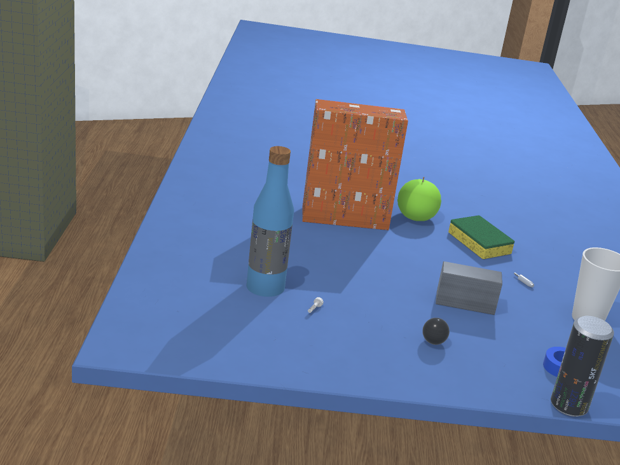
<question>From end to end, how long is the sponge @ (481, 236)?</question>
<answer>about 0.12 m</answer>
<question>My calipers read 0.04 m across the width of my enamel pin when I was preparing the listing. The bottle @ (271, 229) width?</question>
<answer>about 0.06 m</answer>
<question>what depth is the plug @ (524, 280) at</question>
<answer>about 1.48 m</answer>
